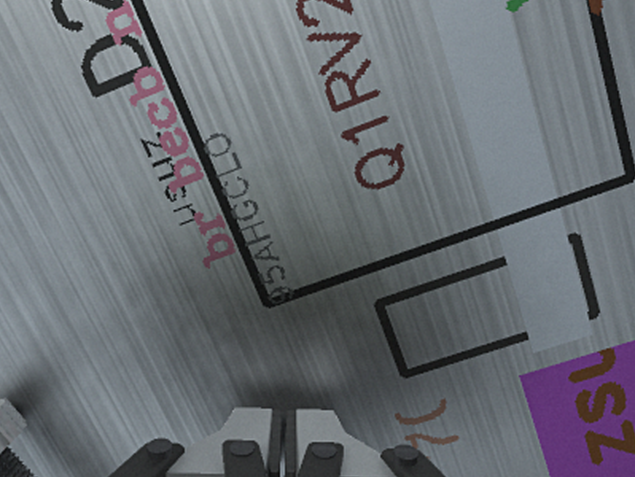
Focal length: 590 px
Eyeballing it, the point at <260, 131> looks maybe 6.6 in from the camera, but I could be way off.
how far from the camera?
~4.5 in
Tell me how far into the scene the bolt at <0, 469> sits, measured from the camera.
~4.8 in
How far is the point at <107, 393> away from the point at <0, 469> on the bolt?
~1 in
